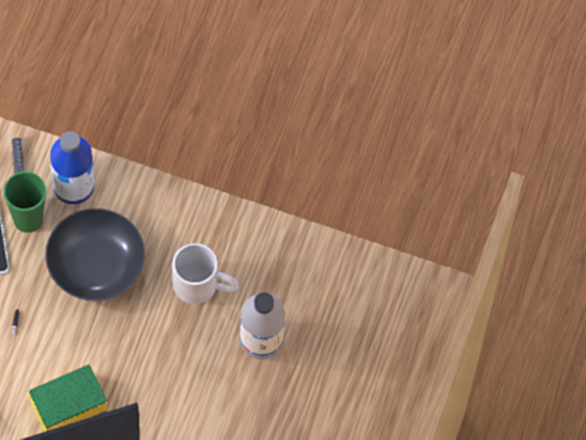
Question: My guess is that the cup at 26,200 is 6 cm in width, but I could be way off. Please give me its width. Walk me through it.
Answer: Distance from the camera ~ 473.7 cm
Endpoints: (6, 202), (44, 202)
Span in the image = 44 - 6 = 38 px
Focal length ~ 3070 px
Real span = distance from the camera * span in the image / focal length = 473.7 * 38 / 3070 = 5.9 cm
